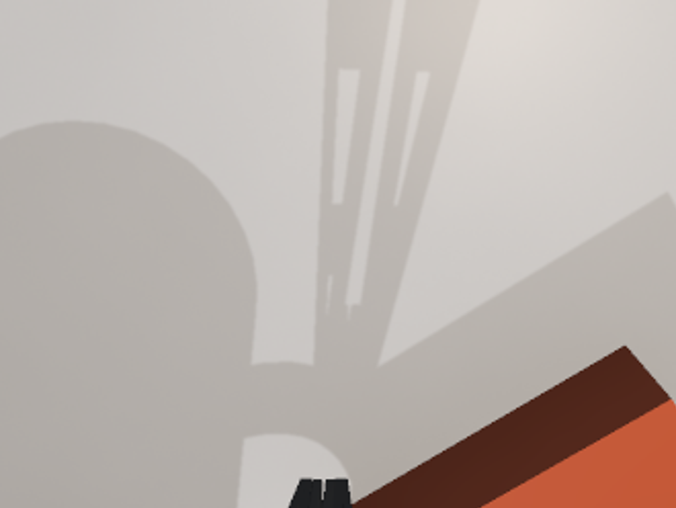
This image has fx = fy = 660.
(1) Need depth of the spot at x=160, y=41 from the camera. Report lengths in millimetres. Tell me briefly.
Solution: It's roughly 134 mm from the lens.
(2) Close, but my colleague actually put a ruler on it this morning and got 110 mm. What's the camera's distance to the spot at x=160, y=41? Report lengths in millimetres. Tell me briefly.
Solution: Based on your figure, 110 mm.
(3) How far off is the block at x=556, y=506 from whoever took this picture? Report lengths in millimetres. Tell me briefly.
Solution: It's 107 mm away.
